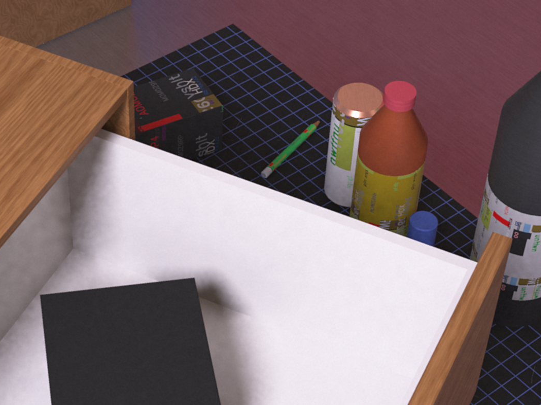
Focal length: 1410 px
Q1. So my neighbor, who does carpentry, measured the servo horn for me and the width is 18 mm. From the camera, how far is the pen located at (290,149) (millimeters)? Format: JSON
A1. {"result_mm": 1539}

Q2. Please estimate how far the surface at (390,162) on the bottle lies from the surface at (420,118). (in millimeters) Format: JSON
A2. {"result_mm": 1590}

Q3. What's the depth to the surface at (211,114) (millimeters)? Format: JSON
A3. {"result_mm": 1501}

